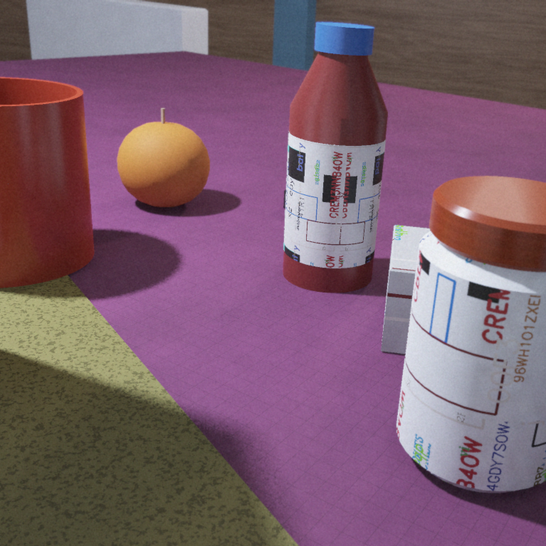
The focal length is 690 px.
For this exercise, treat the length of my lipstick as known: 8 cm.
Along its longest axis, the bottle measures 14 cm.
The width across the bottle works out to 5 cm.
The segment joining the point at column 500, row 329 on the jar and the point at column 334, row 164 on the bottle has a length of 17 cm.
